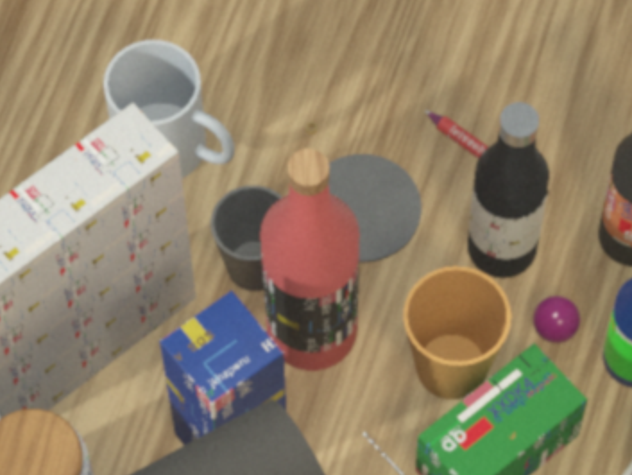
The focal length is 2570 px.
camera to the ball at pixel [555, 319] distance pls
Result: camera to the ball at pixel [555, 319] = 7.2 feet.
7.2 feet

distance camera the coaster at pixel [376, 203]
7.5 feet

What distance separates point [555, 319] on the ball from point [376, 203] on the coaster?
0.7 feet

